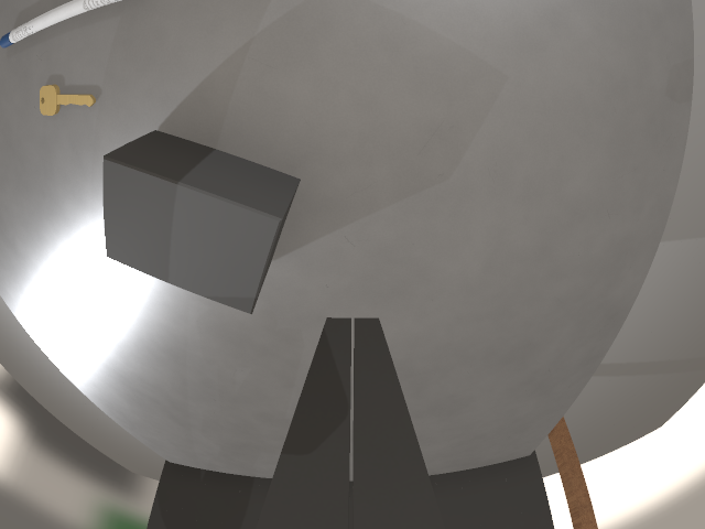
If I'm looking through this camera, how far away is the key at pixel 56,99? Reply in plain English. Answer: Approximately 101 millimeters.
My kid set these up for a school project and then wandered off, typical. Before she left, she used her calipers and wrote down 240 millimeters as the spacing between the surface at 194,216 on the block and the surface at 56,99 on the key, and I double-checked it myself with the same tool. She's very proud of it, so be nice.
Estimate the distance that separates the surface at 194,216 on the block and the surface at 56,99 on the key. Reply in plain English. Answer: 240 millimeters, going by the figure you gave.
